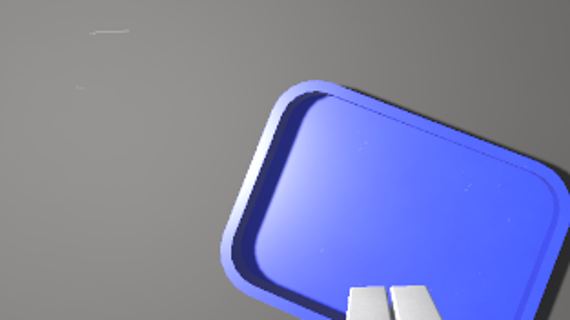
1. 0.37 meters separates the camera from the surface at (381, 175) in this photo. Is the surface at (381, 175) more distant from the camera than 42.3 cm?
Nope
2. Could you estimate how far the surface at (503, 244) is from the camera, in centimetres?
The depth is 35.7 cm.
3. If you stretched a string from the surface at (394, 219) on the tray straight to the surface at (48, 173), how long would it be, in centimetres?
It comes to 19.3 cm.
